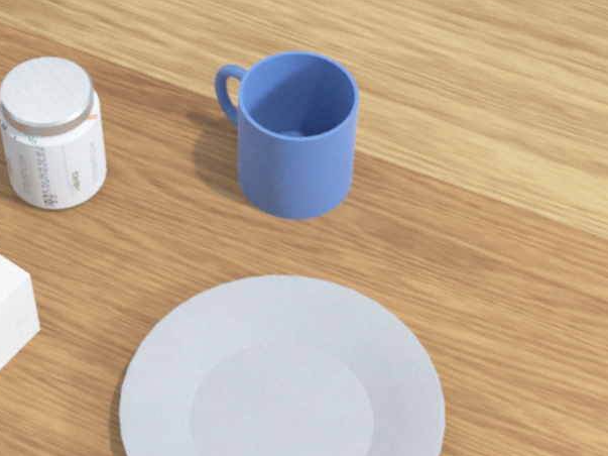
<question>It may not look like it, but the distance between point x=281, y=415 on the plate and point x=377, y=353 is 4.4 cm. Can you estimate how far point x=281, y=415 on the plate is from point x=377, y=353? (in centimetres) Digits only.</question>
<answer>4.4</answer>
